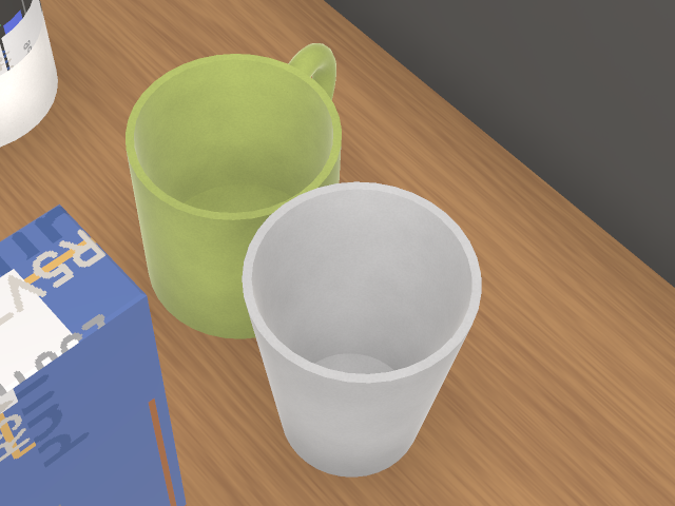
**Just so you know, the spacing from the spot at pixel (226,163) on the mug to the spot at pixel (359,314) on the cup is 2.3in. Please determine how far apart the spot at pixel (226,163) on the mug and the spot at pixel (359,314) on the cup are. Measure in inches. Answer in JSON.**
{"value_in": 2.3}

